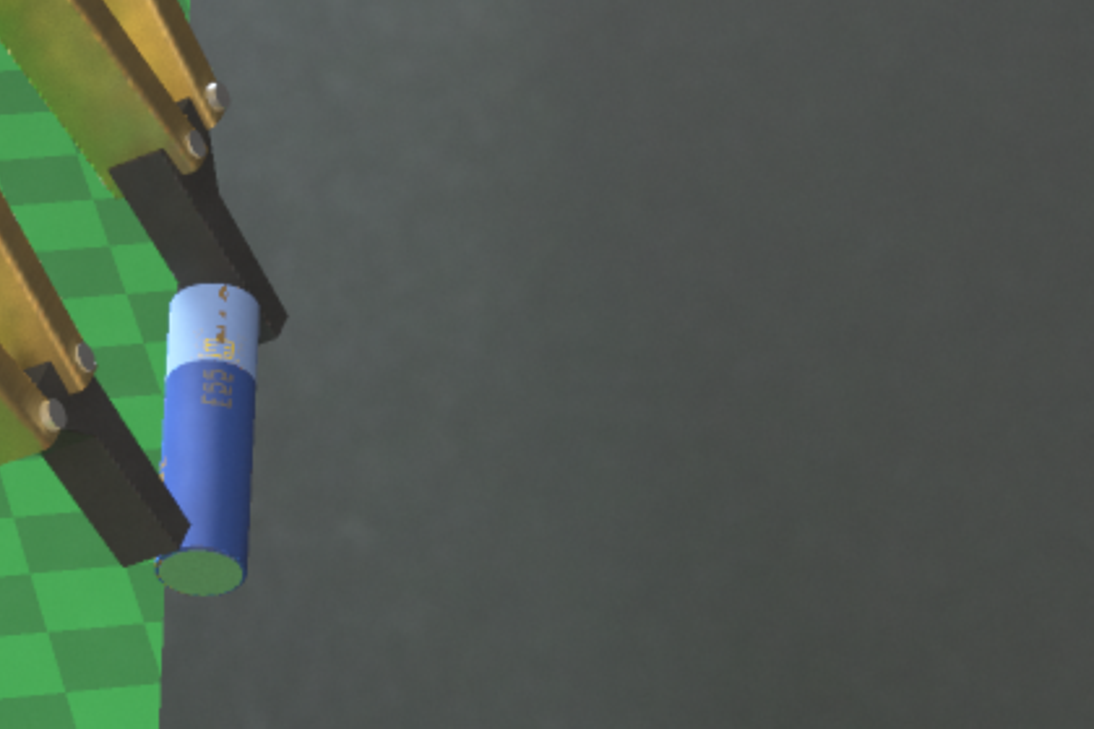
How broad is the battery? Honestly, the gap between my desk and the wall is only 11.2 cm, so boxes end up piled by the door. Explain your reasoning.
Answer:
Depth ≈ 77.6 cm
Edges: (162, 437), (250, 442)
Span in the image = √((250 − 162)² + (442 − 437)²) = 88 px
Focal length ≈ 5000 px
Actual span = depth × span in the image / focal length = 77.6 × 88 / 5000 = 1.4 cm
